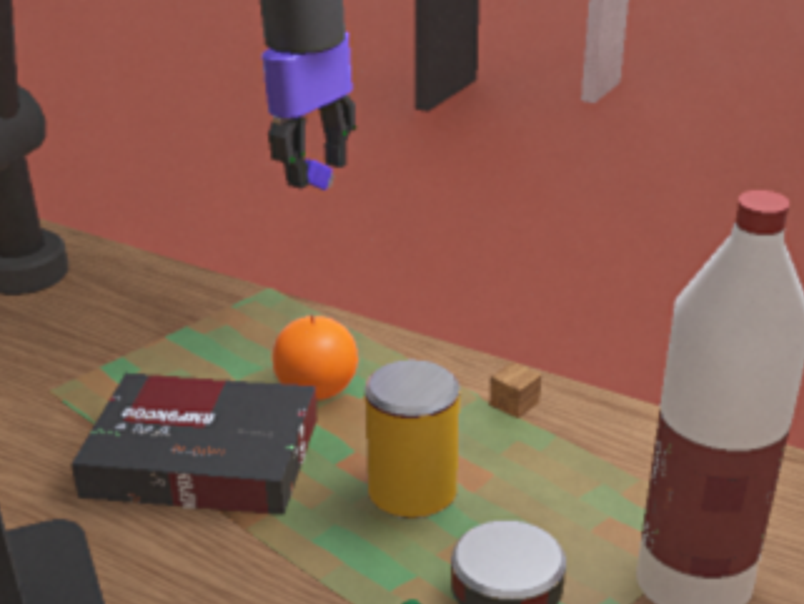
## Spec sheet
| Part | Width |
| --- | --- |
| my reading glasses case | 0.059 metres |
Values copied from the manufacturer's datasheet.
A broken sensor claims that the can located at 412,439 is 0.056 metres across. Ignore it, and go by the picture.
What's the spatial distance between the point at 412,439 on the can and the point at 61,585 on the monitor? 0.286 metres
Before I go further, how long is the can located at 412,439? 0.124 metres
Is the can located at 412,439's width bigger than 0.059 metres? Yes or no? yes
